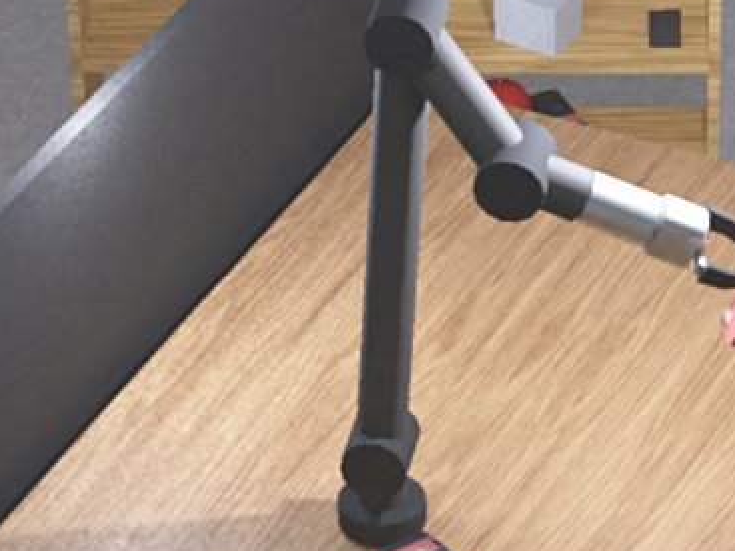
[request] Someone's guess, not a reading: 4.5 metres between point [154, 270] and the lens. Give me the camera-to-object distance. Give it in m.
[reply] about 5.8 metres
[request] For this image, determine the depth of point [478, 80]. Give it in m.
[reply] about 5.2 metres
